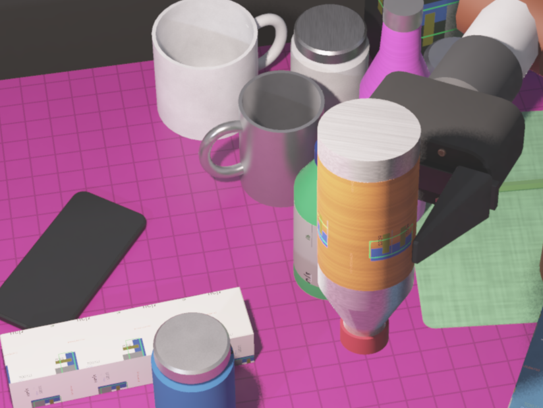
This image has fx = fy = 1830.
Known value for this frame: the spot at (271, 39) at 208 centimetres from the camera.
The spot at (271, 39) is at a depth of 208 centimetres.
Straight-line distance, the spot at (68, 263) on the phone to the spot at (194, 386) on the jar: 23 centimetres.
